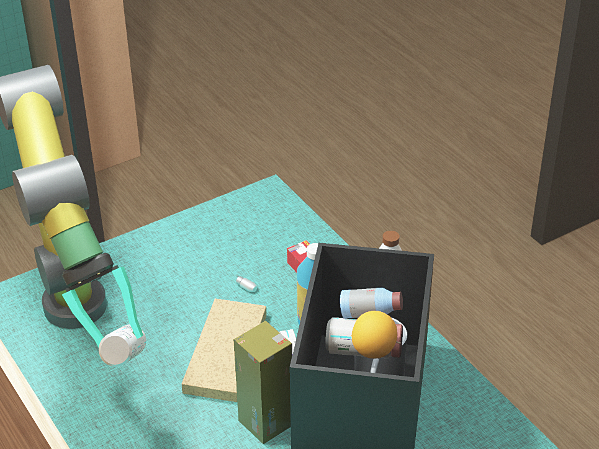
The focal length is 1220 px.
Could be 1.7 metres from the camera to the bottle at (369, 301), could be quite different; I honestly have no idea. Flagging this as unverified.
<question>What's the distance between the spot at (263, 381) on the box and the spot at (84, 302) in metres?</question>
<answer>Approximately 0.48 metres</answer>
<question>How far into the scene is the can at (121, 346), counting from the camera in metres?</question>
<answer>Approximately 1.88 metres</answer>
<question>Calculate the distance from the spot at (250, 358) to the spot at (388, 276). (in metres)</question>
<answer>Approximately 0.32 metres</answer>
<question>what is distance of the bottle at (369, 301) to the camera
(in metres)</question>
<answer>Approximately 2.02 metres</answer>
